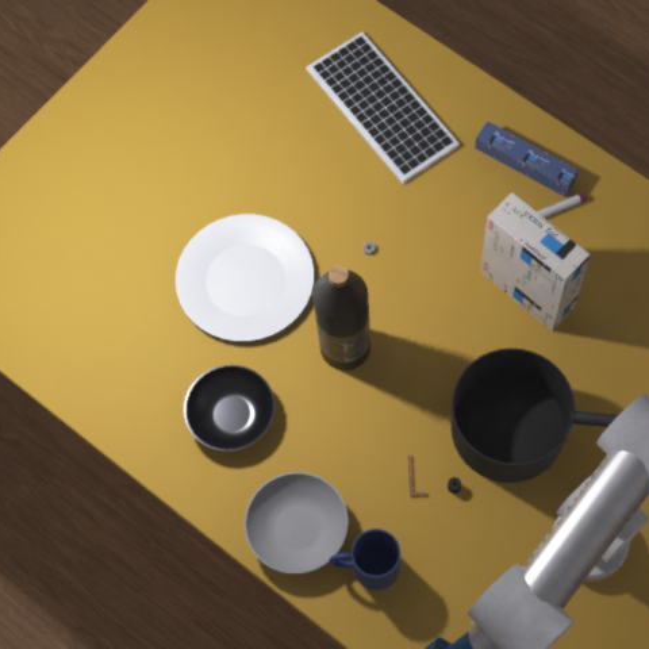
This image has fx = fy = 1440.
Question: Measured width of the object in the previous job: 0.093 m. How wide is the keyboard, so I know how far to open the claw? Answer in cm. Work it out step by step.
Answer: Depth ≈ 265.2 cm
Edge pixels: (357, 128), (408, 85)
Apparent span = √((408 - 357)² + (128 - 85)²) = 67 px
Actual span = depth × apparent span / focal length = 265.2 × 67 / 1440 = 12.3 cm
